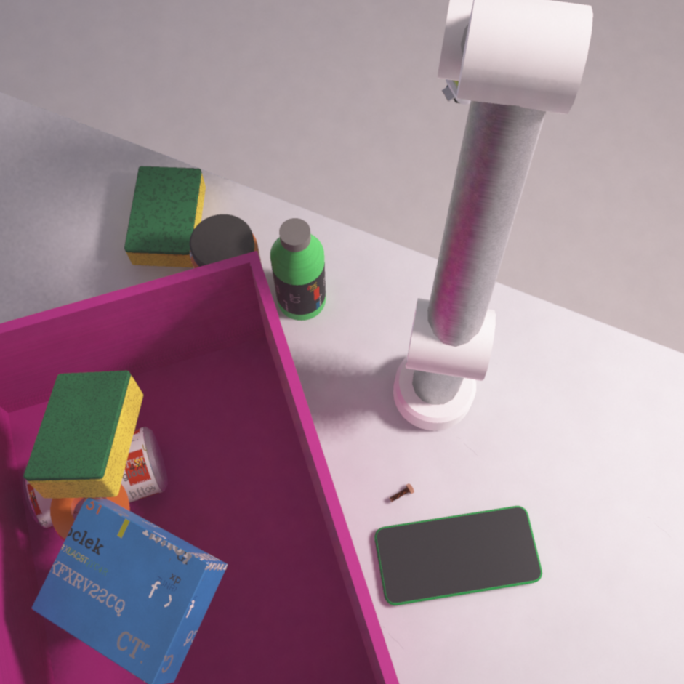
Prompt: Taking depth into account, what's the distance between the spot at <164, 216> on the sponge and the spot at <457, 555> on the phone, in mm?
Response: 481

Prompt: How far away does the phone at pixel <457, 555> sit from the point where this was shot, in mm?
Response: 767

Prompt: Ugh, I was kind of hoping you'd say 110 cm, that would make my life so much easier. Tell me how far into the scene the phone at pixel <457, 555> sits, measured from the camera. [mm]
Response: 767

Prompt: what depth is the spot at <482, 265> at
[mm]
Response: 599

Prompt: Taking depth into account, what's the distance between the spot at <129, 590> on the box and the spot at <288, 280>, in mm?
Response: 328

